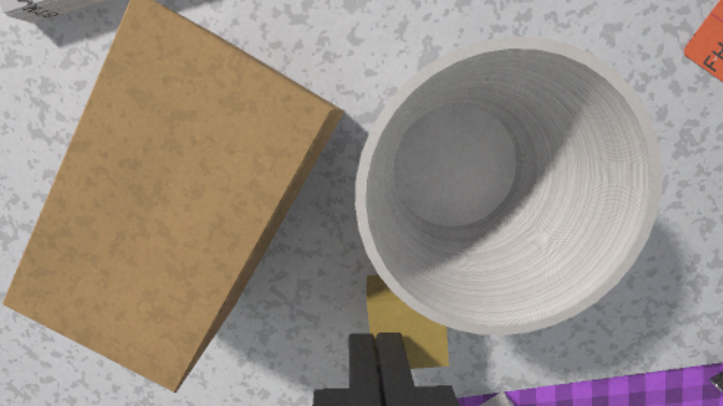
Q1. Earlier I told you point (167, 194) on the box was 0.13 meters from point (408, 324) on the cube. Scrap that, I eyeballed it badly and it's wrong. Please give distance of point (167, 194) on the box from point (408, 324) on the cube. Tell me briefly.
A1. Estimated: 0.105 meters.

